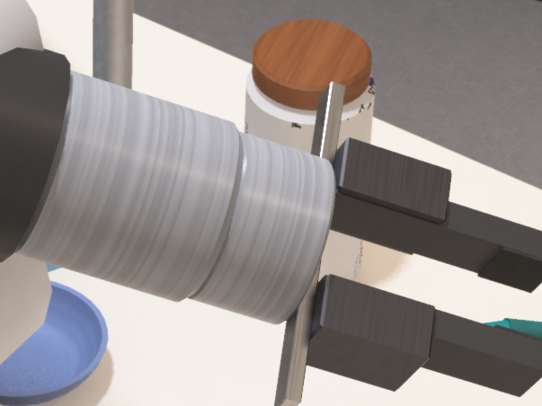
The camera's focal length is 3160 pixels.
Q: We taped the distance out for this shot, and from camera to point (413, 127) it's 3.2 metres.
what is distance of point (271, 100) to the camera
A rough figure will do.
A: The scene depth at point (271, 100) is 1.52 metres.
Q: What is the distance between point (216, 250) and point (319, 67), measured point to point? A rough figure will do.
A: Taking depth into account, point (216, 250) and point (319, 67) are 0.43 metres apart.
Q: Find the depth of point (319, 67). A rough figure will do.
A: The depth of point (319, 67) is 1.51 metres.
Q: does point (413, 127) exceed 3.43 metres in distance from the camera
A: no
